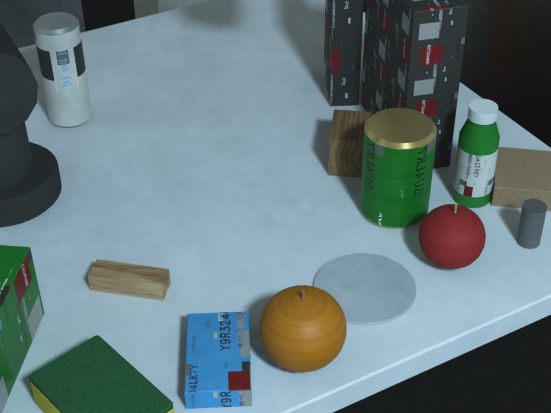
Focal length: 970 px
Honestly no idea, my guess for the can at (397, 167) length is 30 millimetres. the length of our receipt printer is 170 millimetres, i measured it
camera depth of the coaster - 959 millimetres
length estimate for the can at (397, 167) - 126 millimetres
